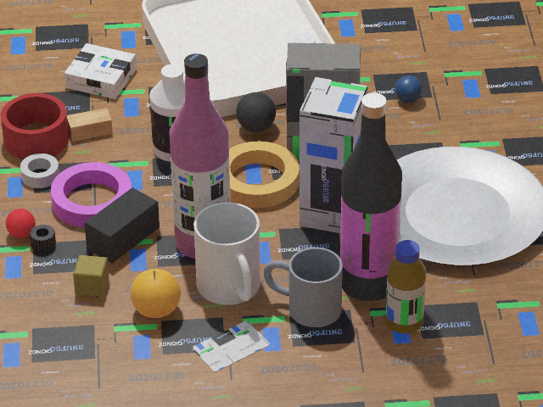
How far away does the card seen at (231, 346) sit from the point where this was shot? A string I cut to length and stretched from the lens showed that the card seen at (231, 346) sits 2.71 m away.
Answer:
2.71 m
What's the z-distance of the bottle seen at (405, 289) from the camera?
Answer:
2.68 m
